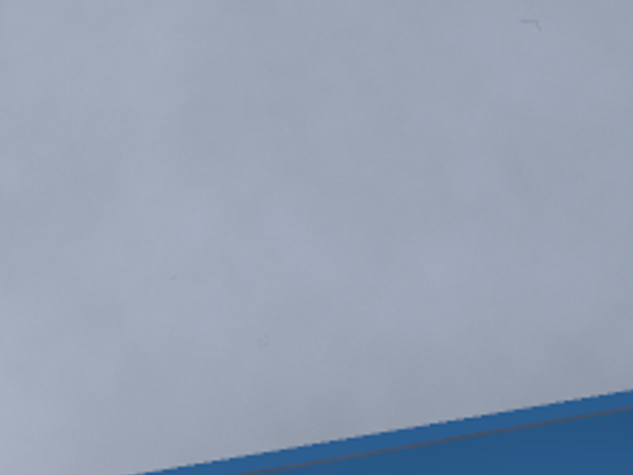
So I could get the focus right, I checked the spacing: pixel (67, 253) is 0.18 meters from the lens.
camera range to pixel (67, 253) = 0.18 meters.
